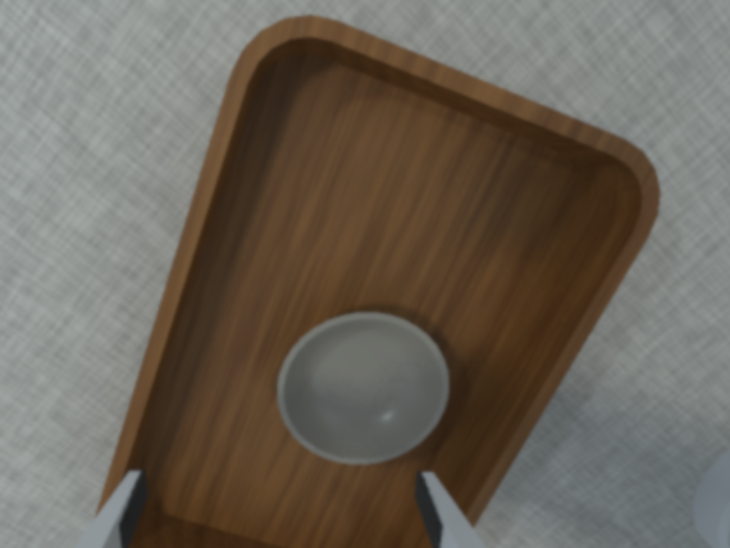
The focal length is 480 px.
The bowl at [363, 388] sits 0.244 m from the camera.
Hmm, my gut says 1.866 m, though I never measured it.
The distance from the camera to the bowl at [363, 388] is 0.244 m.
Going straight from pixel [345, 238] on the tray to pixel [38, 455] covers 0.2 m.
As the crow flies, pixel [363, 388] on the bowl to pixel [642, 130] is 0.171 m.
